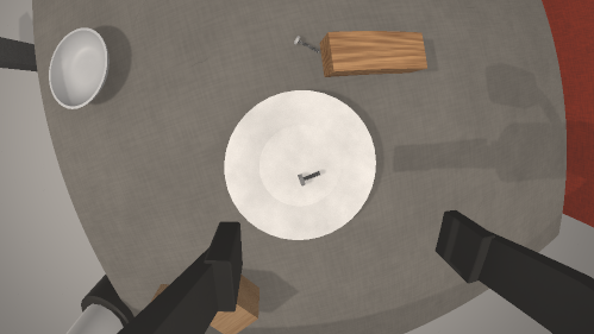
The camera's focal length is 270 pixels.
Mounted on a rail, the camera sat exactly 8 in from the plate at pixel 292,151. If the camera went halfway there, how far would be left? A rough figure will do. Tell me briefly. That comes to 4 in.
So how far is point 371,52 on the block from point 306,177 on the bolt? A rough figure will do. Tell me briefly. 4 in
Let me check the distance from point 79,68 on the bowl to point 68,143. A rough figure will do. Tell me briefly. 3 in
